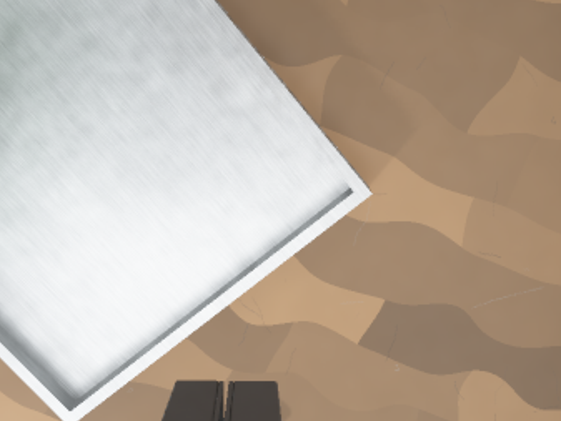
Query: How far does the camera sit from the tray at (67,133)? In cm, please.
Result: 39.8
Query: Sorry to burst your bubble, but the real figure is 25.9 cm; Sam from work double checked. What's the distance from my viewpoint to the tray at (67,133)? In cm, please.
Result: 25.9
